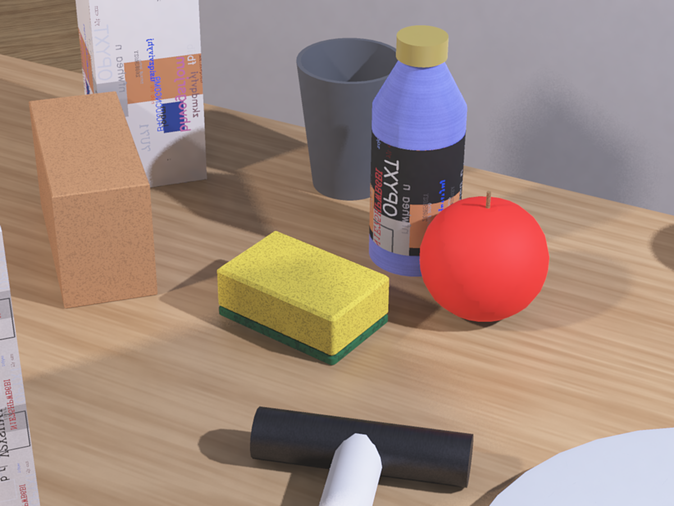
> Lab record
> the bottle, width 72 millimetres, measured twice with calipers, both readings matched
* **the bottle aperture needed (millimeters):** 72
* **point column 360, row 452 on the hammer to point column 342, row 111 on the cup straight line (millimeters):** 371
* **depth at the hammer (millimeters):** 912
